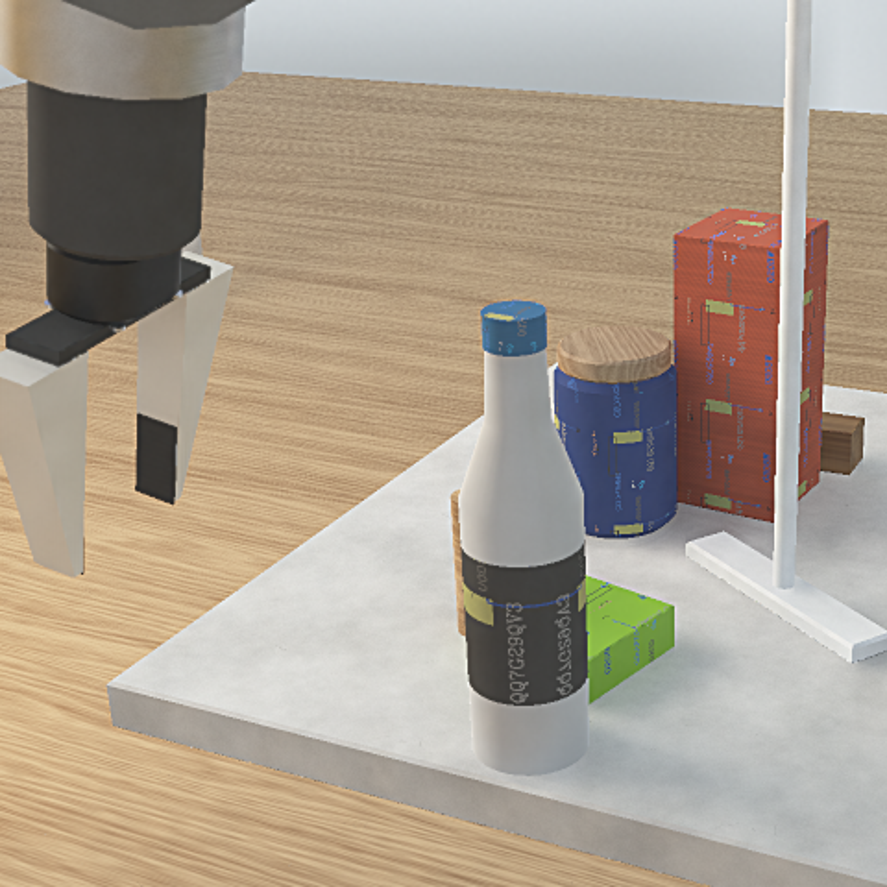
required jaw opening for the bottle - 5.8 centimetres
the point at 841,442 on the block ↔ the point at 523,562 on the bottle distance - 42.5 centimetres
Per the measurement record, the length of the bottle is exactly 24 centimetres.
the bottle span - 24 centimetres
